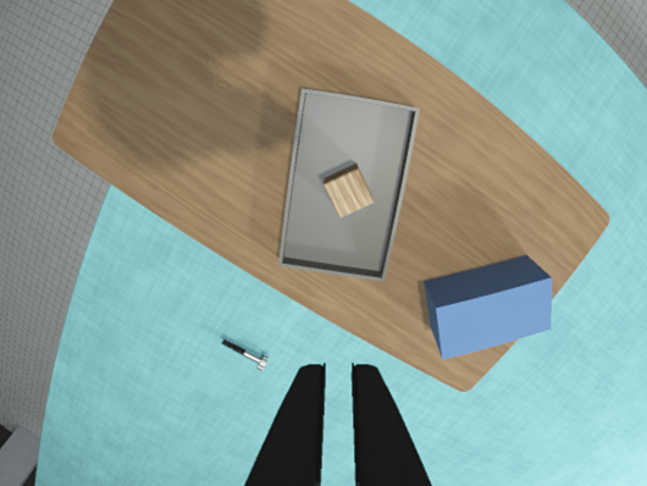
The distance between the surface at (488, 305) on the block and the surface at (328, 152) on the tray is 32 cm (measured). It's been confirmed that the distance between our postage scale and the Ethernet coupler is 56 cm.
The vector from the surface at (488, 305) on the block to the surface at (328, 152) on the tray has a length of 32 cm.
